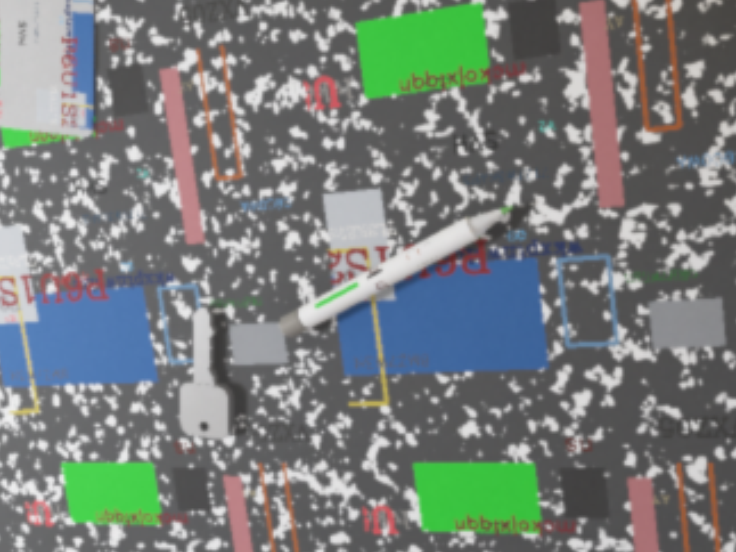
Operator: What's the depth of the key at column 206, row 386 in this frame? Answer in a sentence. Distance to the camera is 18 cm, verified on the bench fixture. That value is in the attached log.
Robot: The camera is 18 cm from the key at column 206, row 386.
